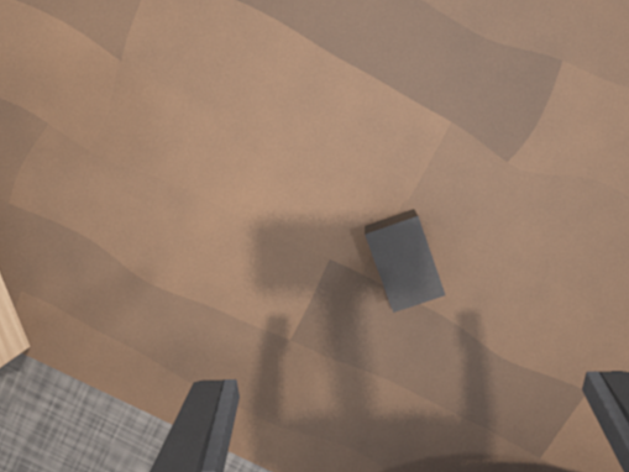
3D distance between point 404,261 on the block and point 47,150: 5.9 in.
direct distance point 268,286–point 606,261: 5.4 in.
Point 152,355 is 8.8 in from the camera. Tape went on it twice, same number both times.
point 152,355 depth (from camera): 8.8 in.
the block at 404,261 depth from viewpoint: 7.5 in.
